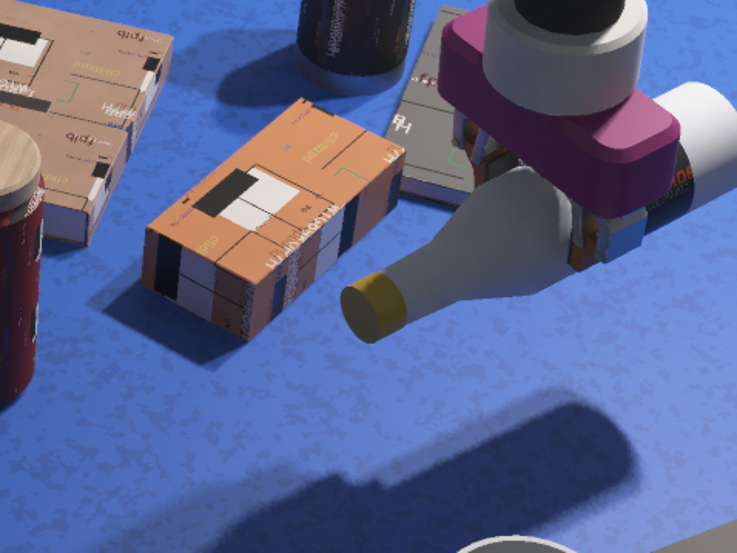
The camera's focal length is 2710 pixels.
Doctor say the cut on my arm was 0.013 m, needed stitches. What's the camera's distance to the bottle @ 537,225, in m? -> 1.32 m
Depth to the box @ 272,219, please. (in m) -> 1.47 m
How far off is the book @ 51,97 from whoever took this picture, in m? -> 1.56 m
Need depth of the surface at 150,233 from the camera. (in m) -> 1.46 m
